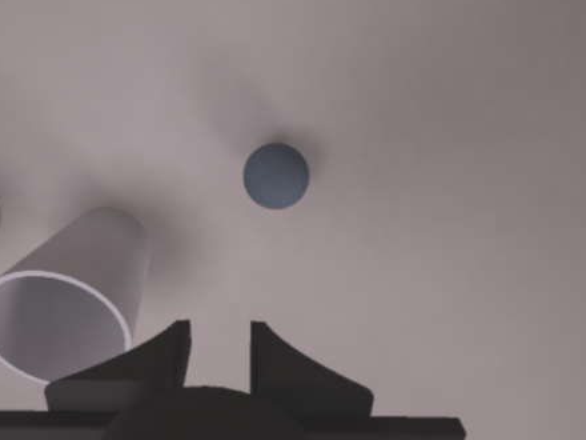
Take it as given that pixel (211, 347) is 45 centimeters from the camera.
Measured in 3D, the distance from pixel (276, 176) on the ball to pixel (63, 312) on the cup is 21.5 centimeters.
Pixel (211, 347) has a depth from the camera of 45 centimeters.
